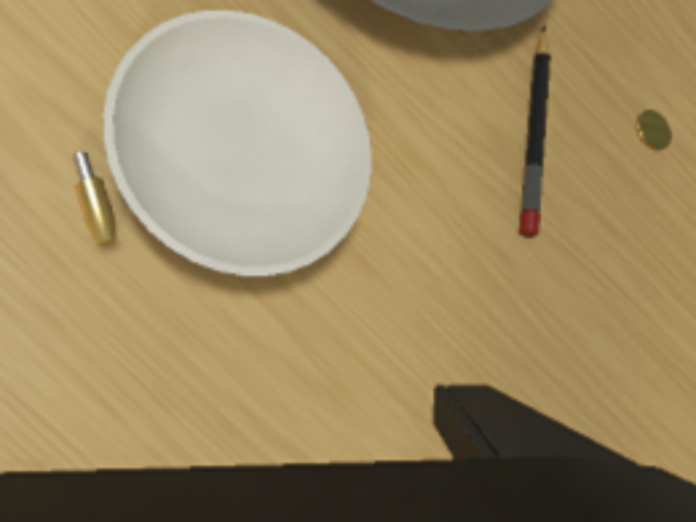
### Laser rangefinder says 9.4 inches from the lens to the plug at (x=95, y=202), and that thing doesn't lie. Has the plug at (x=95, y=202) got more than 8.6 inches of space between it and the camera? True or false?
true

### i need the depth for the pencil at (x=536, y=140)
about 14.3 inches

